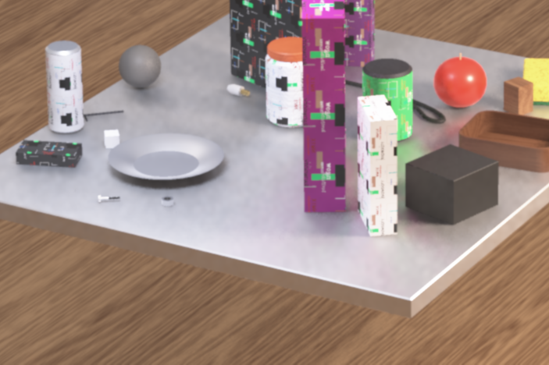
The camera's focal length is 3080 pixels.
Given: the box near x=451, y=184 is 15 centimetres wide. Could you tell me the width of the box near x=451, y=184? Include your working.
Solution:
Actual size = 15.0 cm (given)
No estimate is needed, so the answer is 15.0 cm.
